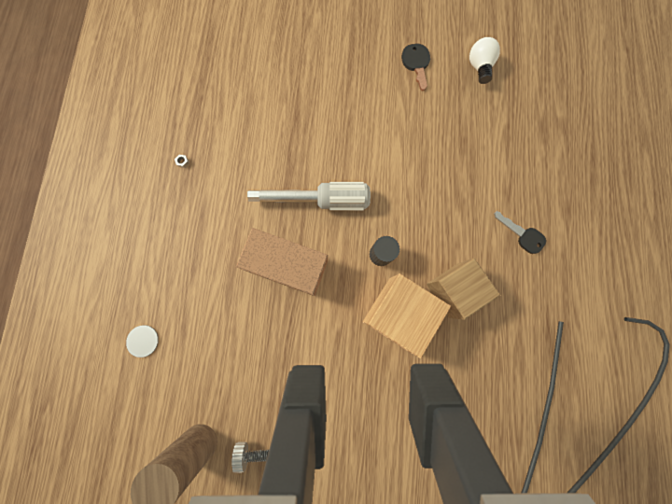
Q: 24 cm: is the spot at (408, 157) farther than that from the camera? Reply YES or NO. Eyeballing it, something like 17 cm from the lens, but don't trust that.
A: YES.
